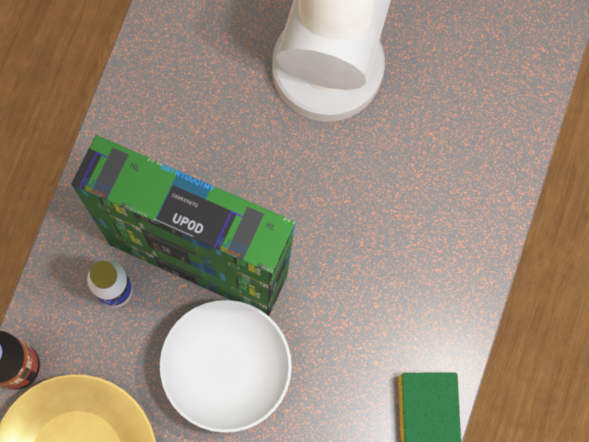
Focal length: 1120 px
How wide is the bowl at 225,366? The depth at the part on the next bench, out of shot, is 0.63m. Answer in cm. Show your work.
Depth ≈ 129.6 cm
Edges: (160, 366), (291, 366)
Apparent size = 291 − 160 = 131 px
Real size = depth × apparent size / focal length = 129.6 × 131 / 1120 = 15.2 cm
